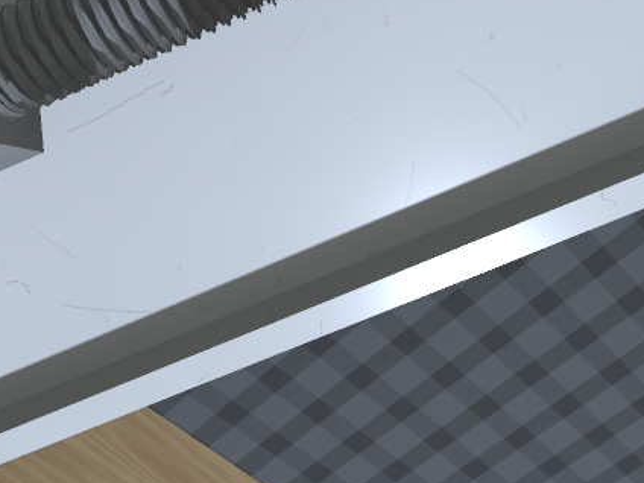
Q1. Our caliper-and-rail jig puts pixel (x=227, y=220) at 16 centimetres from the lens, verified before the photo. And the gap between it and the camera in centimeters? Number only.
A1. 16

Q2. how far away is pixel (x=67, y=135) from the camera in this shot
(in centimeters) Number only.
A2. 15

